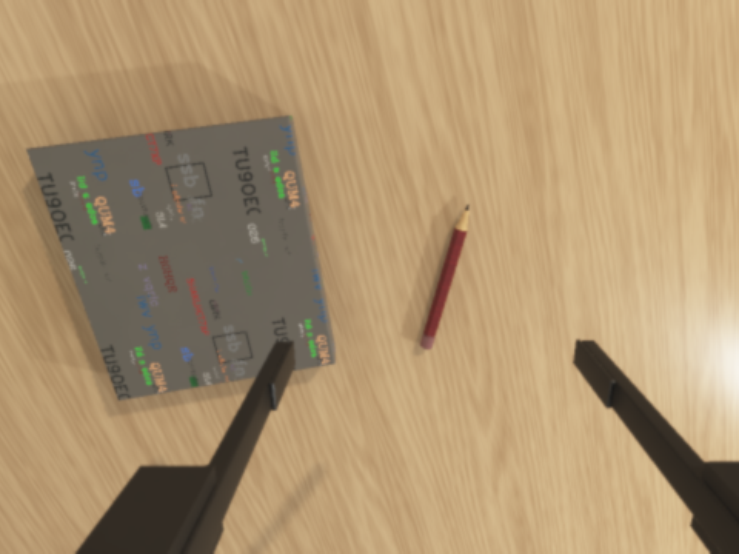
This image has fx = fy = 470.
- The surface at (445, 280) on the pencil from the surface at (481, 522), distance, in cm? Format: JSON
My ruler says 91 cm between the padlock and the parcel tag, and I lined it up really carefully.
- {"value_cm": 19.6}
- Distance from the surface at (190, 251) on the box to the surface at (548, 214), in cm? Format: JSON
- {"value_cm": 20.1}
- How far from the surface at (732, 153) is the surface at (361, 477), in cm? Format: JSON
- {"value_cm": 31.3}
